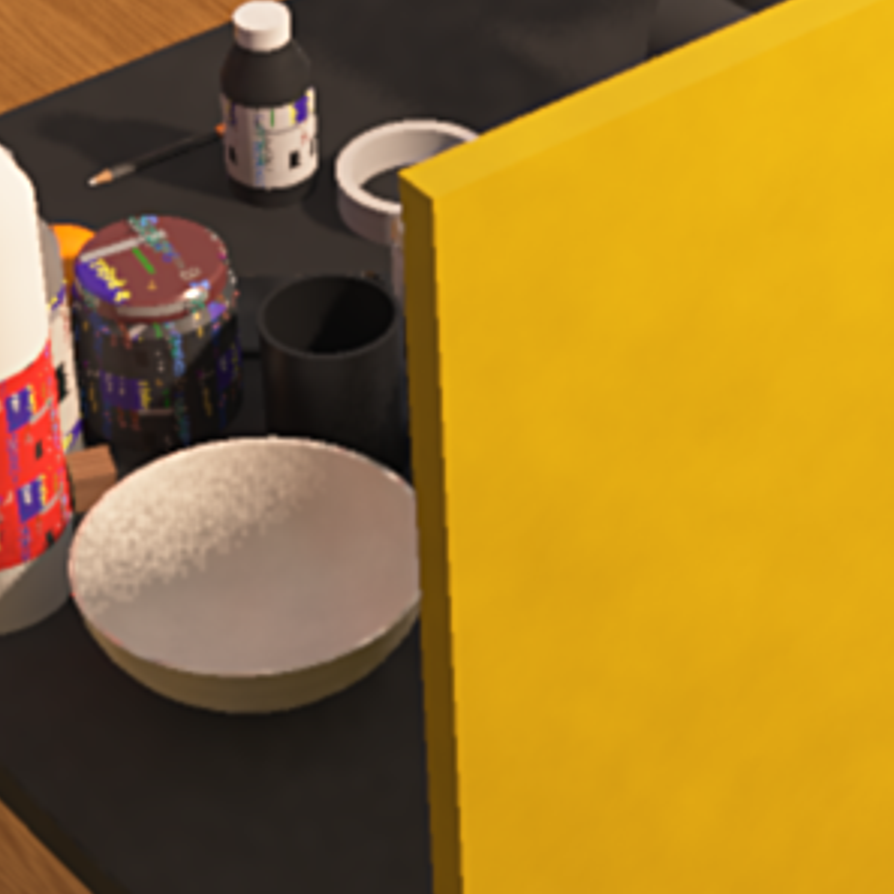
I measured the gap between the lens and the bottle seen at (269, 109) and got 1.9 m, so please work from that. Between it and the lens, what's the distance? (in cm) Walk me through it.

Depth = 190.0 cm, as given
There's nothing to calculate: the depth is 190.0 cm.
